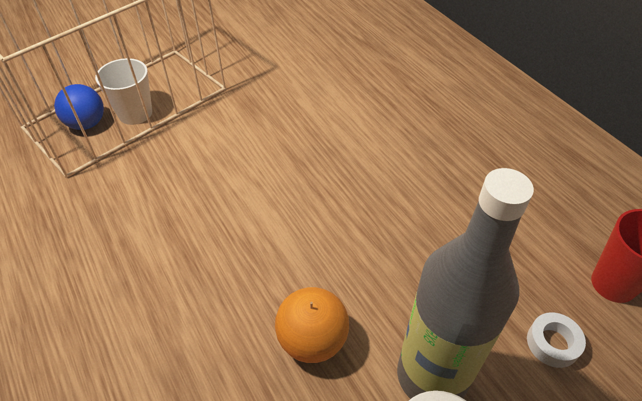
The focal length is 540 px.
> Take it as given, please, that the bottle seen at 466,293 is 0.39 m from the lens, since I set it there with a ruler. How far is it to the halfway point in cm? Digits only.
19.5
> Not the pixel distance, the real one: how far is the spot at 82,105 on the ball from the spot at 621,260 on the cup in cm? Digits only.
71.5
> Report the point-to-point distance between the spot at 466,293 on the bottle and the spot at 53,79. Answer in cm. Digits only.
78.8
